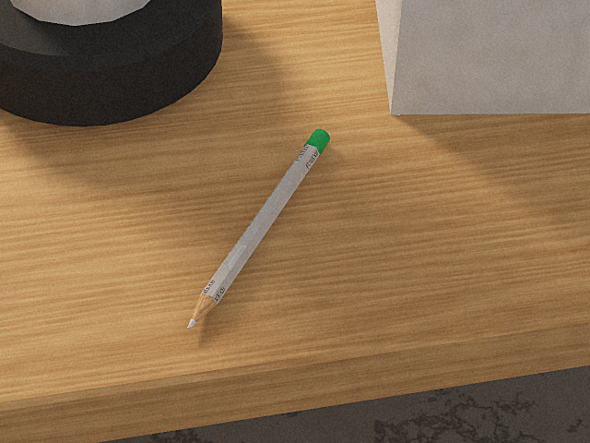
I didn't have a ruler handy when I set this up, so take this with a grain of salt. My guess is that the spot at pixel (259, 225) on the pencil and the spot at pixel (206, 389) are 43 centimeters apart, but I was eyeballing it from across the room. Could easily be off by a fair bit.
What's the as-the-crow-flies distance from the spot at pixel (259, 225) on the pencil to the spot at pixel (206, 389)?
6.4 centimeters
